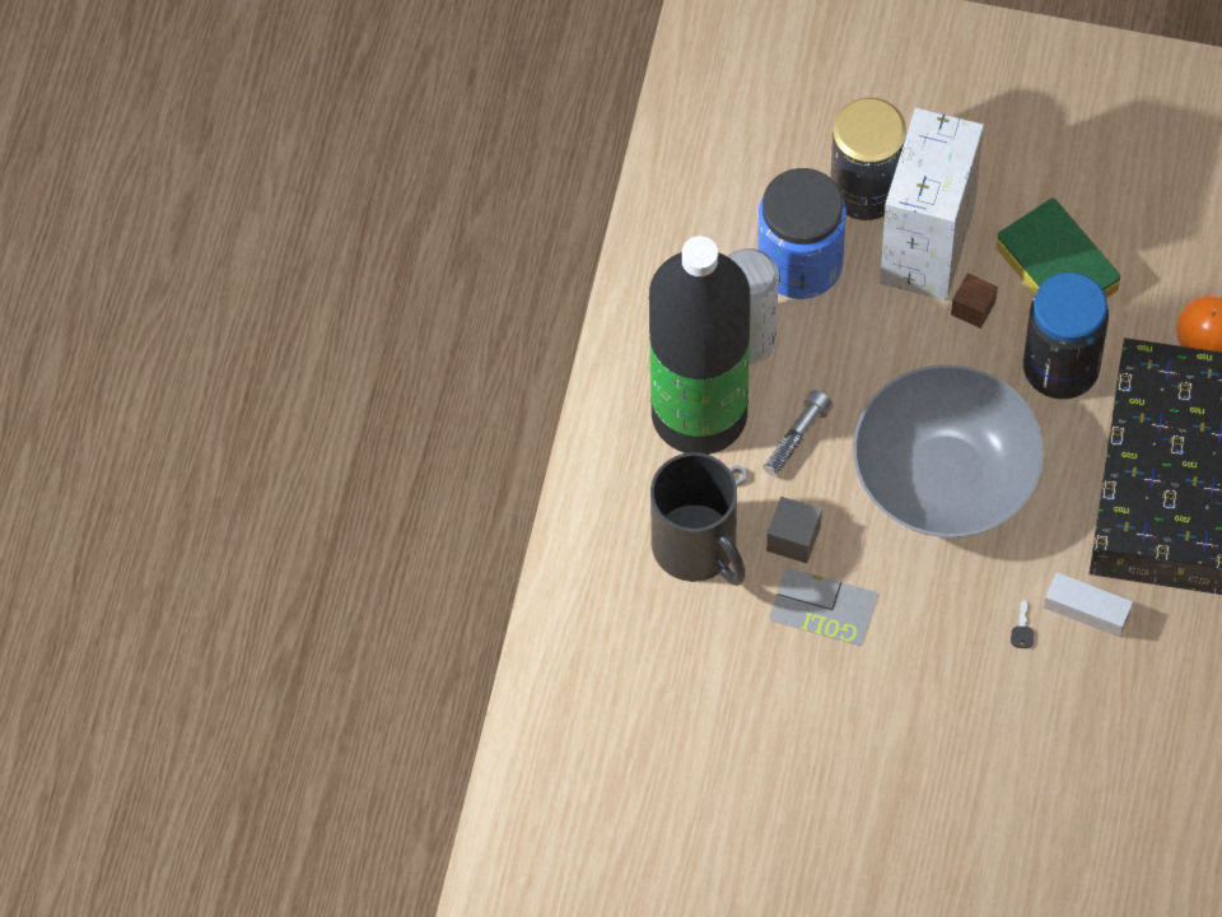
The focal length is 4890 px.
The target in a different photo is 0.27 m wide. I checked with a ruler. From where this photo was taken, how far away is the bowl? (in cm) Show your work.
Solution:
Actual size: about 16.6 cm
Endpoints: (883, 385), (1013, 515)
Size in the image = sqrt((1013 - 883)^2 + (515 - 385)^2) = 184 px
Distance from the camera = focal length * actual size / size in the image = 4890 * 16.6 / 184 = 441.2 cm
